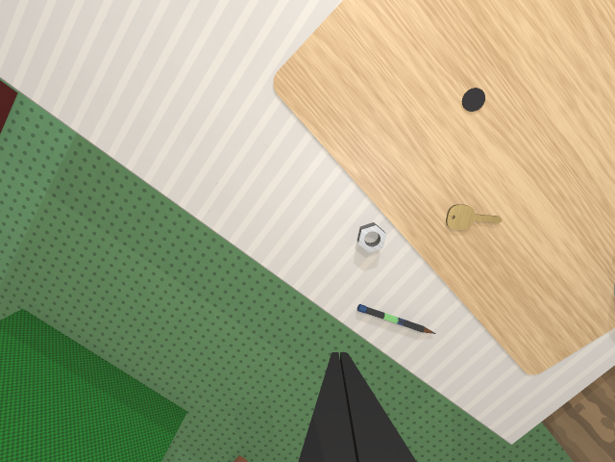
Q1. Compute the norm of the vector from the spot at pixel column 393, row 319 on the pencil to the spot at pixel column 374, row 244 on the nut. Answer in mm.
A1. 90 millimeters.

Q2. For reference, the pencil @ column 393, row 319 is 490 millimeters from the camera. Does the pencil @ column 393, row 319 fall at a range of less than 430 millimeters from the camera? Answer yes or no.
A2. No.

